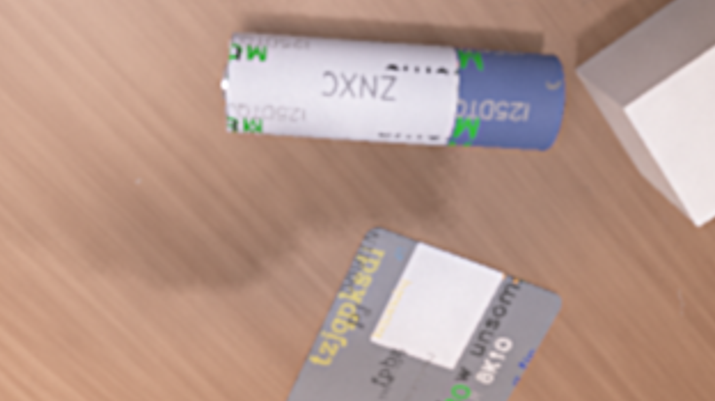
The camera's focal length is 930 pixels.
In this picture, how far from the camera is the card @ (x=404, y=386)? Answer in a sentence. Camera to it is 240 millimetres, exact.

That's 240 millimetres.

